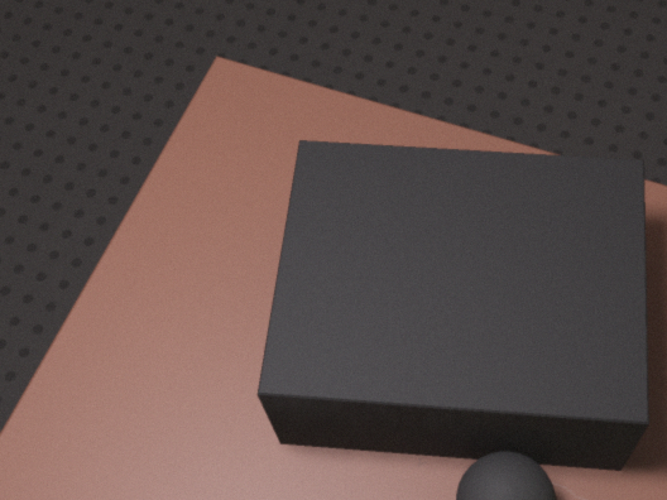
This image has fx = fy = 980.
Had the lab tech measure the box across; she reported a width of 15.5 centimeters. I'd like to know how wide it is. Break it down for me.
Actual size = 15.5 cm, as given
So the width is 15.5 cm.
